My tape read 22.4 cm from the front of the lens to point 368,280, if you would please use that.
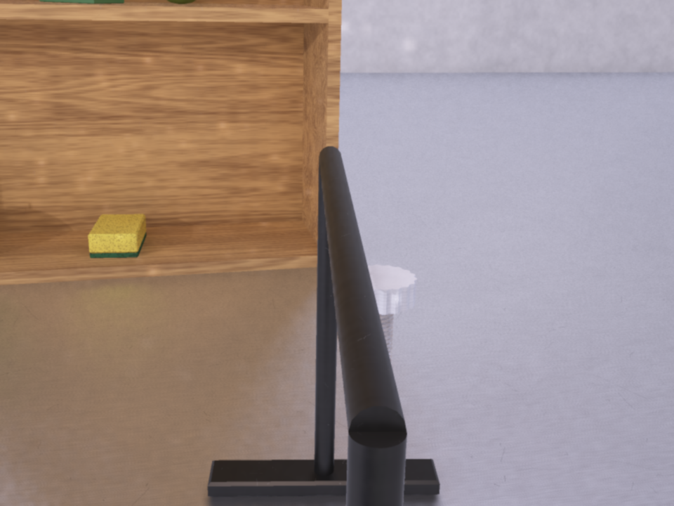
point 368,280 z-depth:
22.4 cm
